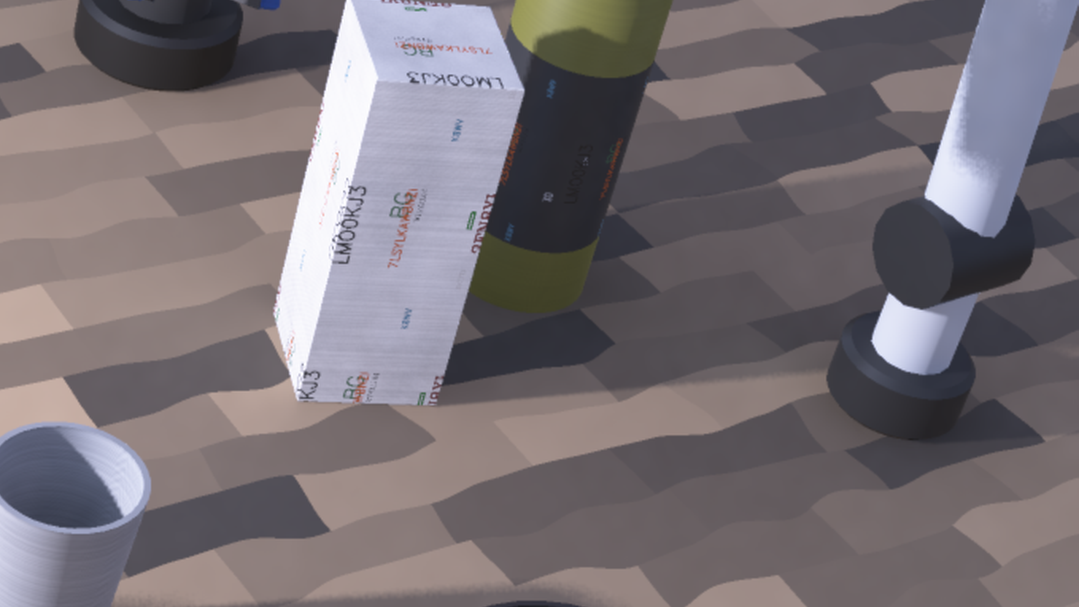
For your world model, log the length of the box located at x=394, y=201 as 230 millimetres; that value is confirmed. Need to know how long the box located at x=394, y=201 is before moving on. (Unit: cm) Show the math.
Physical span = 23.0 cm (your figure)
Answer: 23.0 cm
